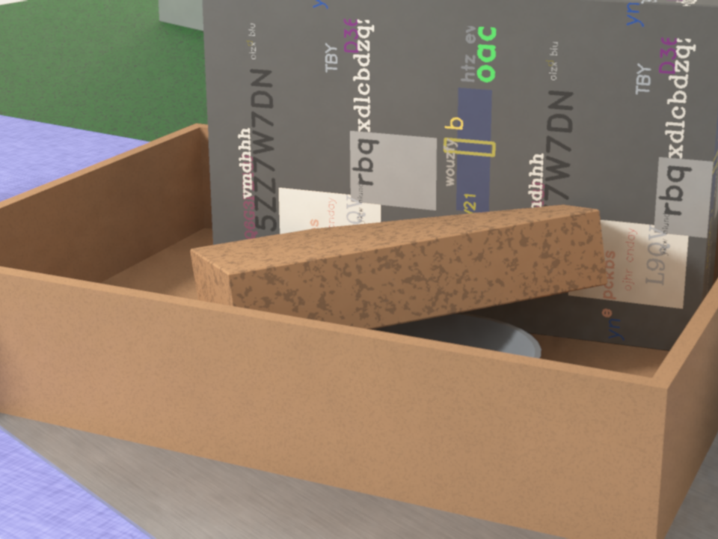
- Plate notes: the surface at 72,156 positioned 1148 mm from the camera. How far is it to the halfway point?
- 574 mm
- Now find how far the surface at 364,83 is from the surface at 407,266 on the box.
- 131 mm
